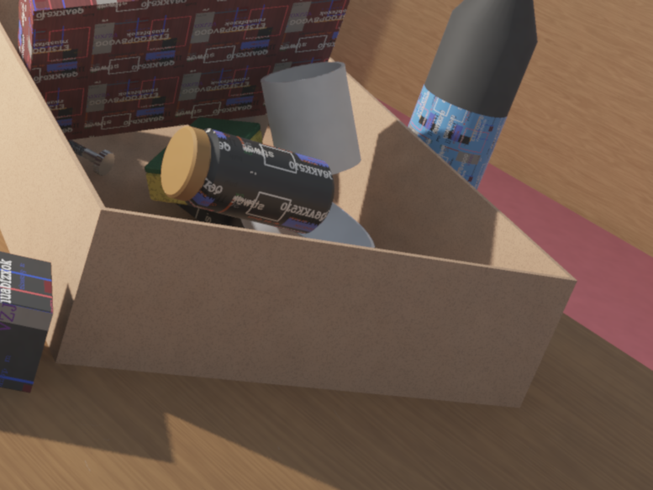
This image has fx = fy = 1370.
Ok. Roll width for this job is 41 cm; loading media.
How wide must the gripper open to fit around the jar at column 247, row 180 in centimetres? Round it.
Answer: around 6 cm
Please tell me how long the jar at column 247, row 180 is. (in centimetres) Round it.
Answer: around 13 cm
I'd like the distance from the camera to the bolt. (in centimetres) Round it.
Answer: around 128 cm
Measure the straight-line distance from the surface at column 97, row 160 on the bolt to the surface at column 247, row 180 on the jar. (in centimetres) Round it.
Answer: around 29 cm
